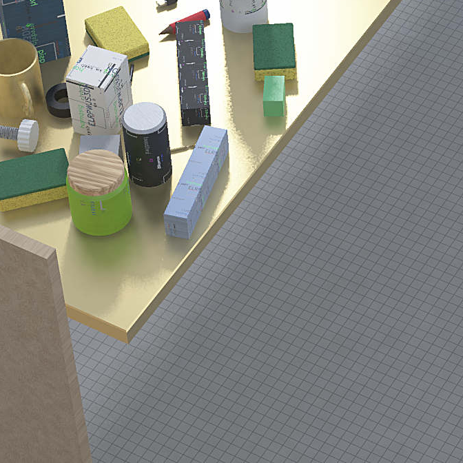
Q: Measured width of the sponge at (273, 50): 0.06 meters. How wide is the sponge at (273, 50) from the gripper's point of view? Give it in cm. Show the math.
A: Physical size = 6.0 cm (given)
No estimate is needed, so the answer is 6.0 cm.
